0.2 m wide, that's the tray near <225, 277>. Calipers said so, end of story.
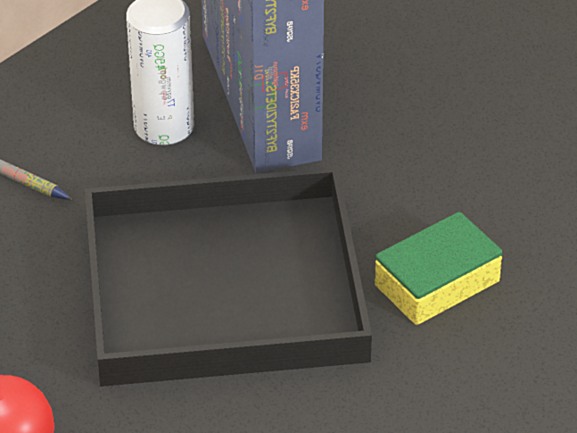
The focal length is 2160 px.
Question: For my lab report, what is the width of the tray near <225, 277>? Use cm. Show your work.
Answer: True size ≈ 20.0 cm (from the question)
So the width is 20.0 cm.
